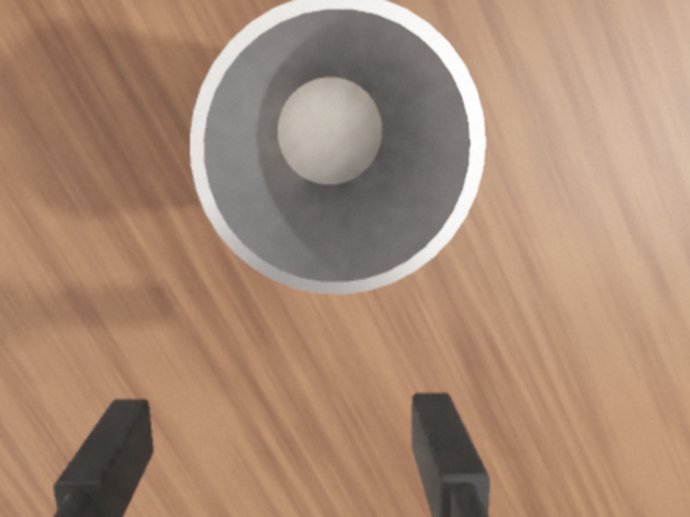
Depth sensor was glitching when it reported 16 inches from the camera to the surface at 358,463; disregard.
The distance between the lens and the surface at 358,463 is 11.6 inches.
